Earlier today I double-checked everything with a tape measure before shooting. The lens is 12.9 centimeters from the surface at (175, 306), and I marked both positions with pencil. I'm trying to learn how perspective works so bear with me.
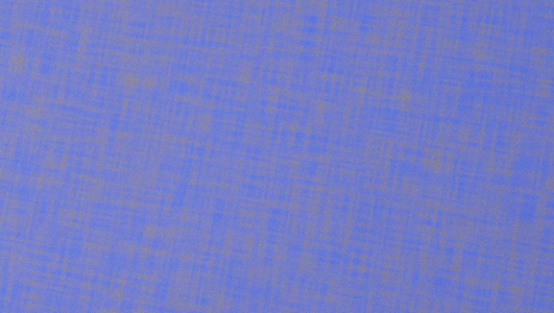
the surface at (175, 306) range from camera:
12.9 centimeters.
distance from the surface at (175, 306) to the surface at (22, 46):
8 centimeters.
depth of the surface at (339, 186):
13.1 centimeters.
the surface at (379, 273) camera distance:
12.8 centimeters.
